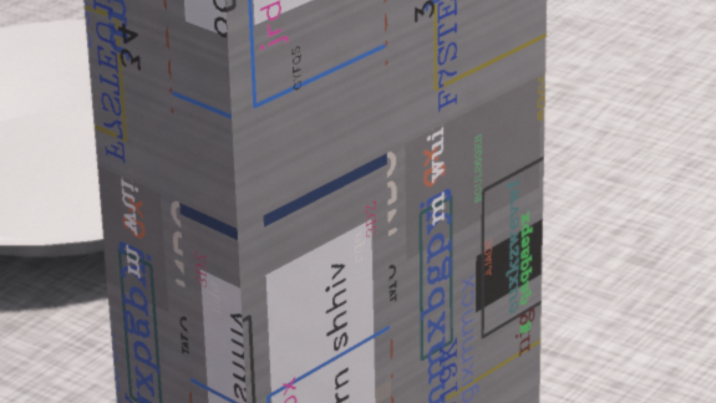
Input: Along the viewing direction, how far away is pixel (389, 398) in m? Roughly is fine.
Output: 0.45 metres
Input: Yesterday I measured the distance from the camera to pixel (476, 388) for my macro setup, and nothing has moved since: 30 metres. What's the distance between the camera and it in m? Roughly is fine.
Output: Roughly 0.47 metres. The 30 metres figure must have the wrong number or unit.
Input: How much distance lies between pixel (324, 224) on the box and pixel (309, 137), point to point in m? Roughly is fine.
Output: 0.02 metres
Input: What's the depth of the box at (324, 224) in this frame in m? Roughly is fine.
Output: 0.42 metres
